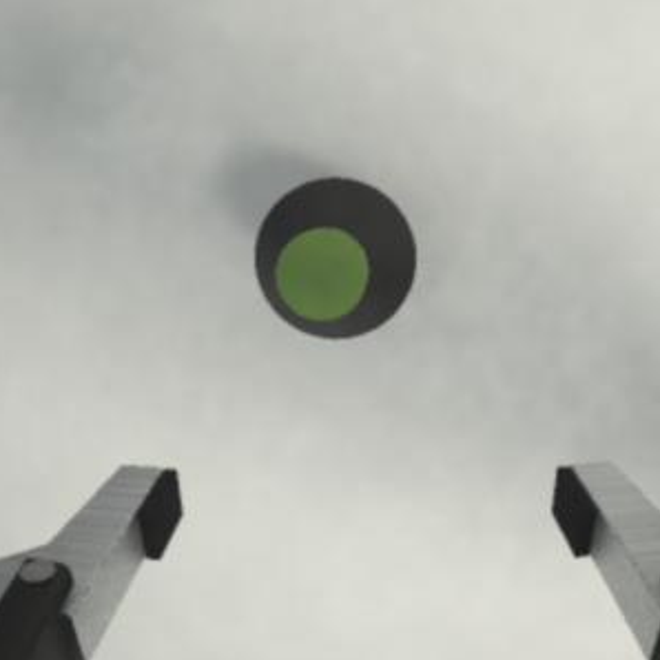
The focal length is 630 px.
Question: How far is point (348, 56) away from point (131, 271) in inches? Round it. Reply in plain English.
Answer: Measured in 3D, the distance from point (348, 56) to point (131, 271) is 7 inches.

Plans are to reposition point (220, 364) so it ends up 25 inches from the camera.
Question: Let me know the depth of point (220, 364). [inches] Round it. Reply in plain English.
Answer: Seen from the camera, point (220, 364) lies at a depth of 15 inches.

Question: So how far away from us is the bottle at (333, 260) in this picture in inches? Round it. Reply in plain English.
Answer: The distance from the camera to the bottle at (333, 260) is 8 inches.

